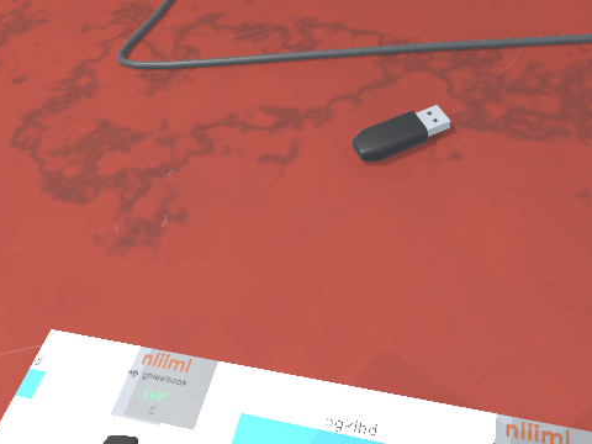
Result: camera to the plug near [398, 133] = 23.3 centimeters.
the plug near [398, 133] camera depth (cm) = 23.3
